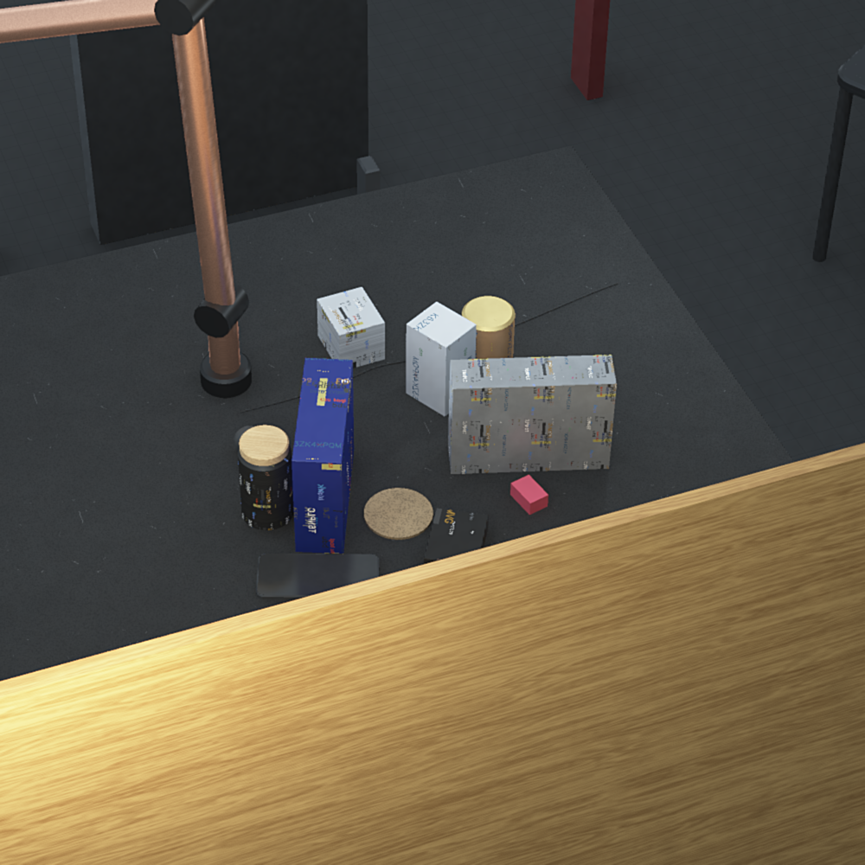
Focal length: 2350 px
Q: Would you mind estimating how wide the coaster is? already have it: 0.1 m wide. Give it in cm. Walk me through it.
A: Actual span = 10.0 cm (as stated)
So the width is 10.0 cm.
